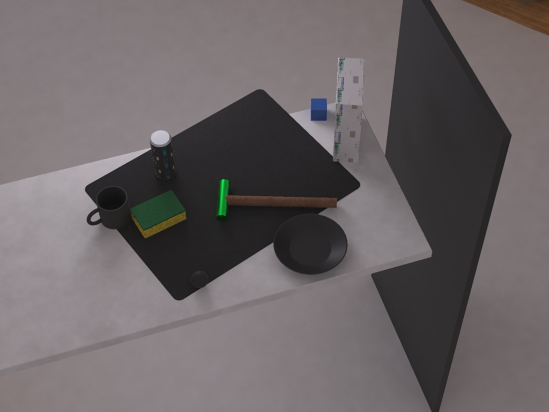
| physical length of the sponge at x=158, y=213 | 0.12 m |
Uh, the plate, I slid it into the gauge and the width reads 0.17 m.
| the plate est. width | 0.17 m |
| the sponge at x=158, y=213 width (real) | 0.08 m |
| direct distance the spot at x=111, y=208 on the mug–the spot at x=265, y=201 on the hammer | 0.37 m |
